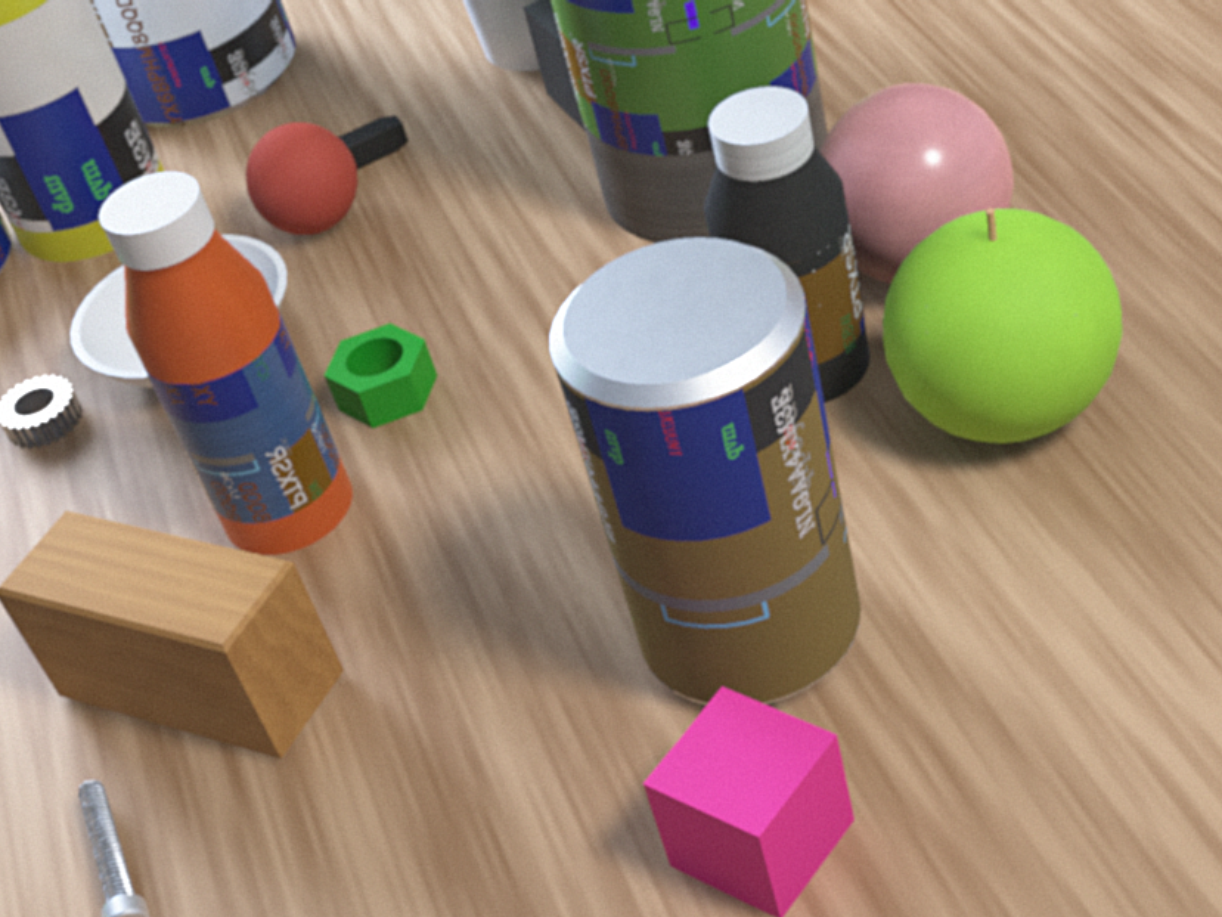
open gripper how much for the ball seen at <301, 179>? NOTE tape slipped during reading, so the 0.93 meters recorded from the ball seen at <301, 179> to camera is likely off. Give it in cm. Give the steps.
Distance ≈ 75.8 cm
Edges: (245, 178), (356, 178)
Span in pixels = 356 − 245 = 111 px
Focal length ≈ 1990 px
Physical span = distance × span in pixels / focal length = 75.8 × 111 / 1990 = 4.2 cm
